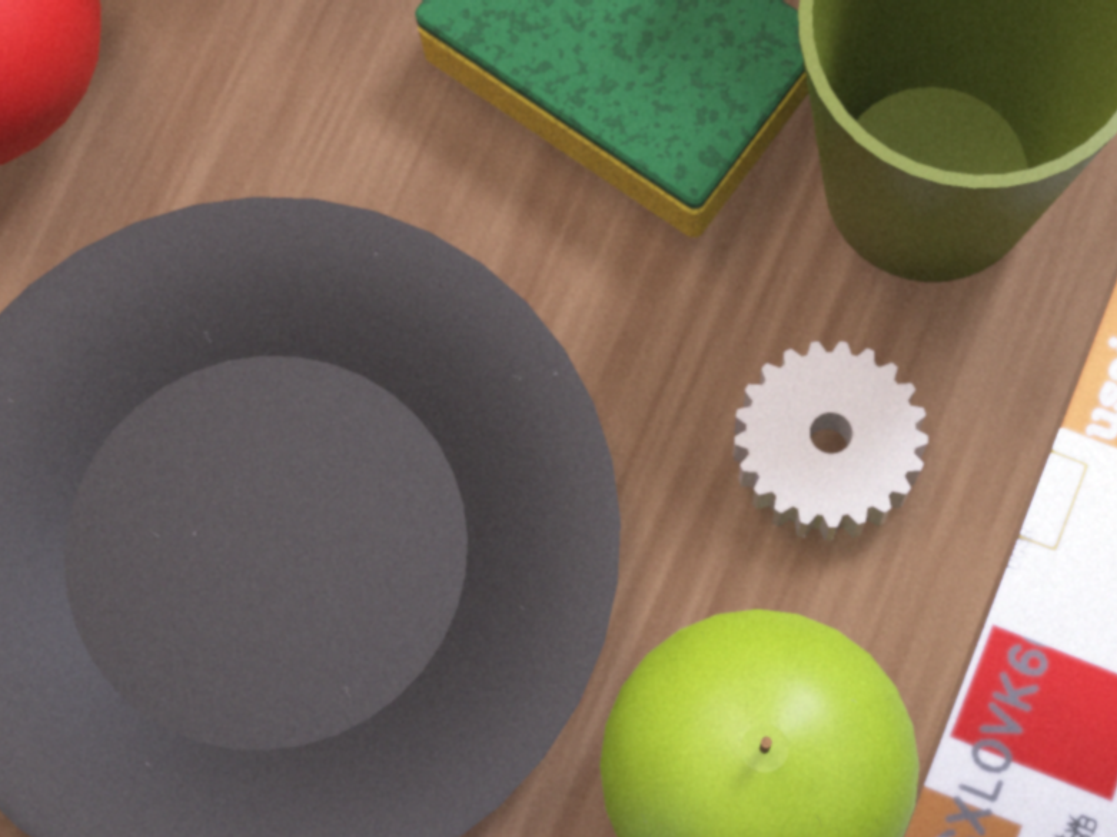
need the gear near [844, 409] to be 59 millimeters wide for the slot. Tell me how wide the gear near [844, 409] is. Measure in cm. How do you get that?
Distance from the camera: about 56.1 cm
Edge pixels: (734, 441), (926, 441)
Apparent size = 926 - 734 = 192 px
Focal length: about 2210 px
Physical size = distance from the camera * apparent size / focal length = 56.1 * 192 / 2210 = 4.9 cm
